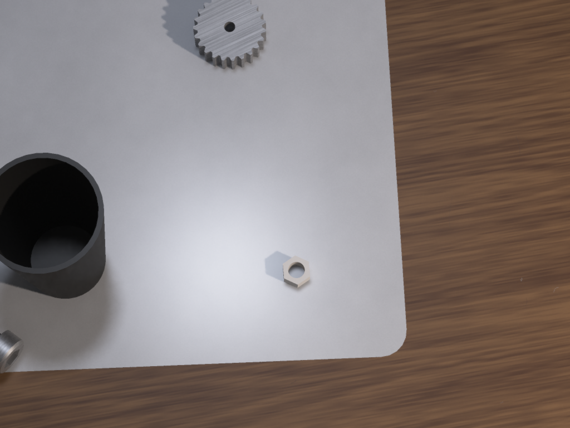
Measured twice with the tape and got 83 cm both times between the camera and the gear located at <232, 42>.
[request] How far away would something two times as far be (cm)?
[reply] It works out to 166 cm.
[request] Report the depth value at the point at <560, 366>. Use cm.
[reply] 79.4 cm.
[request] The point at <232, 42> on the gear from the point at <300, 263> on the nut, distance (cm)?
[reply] 12.9 cm
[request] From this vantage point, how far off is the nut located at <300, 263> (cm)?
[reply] The camera is 80.2 cm from the nut located at <300, 263>.
